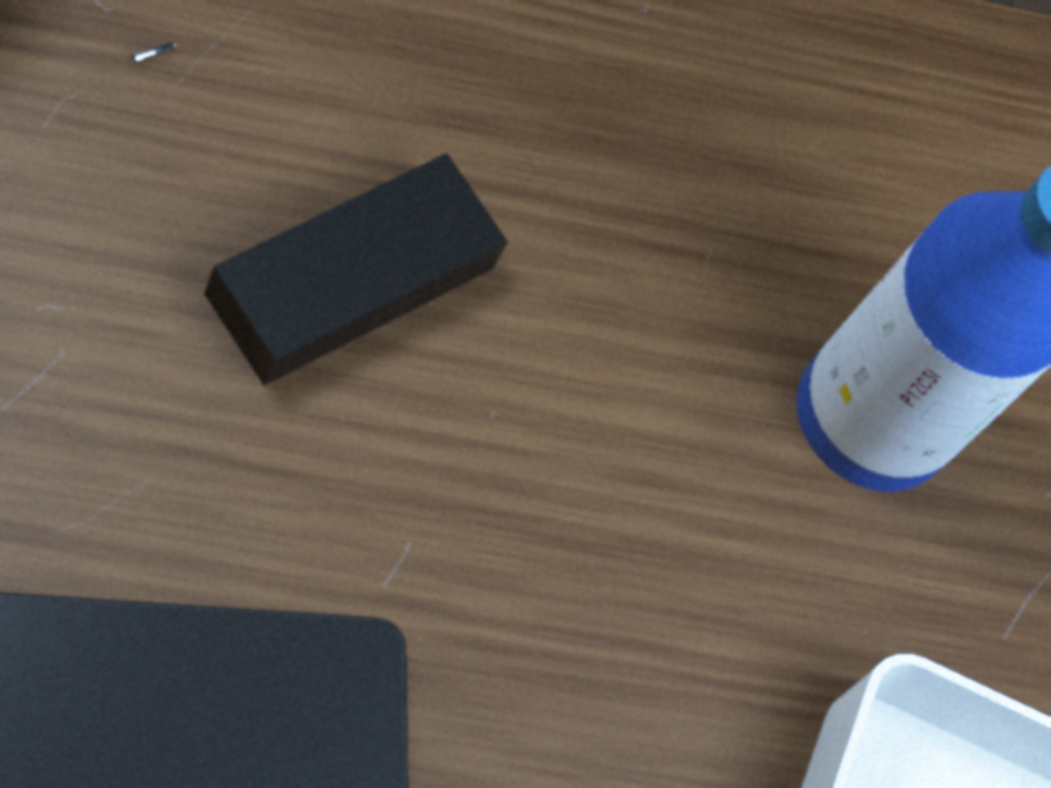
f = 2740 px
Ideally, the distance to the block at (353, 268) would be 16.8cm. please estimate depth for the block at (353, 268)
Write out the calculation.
True size ≈ 4.7 cm
Edges: (327, 211), (384, 324)
Size in the image = sqrt((384 - 327)^2 + (324 - 211)^2) = 127 px
Distance = focal length * true size / size in the image = 2740 * 4.7 / 127 = 101.4 cm
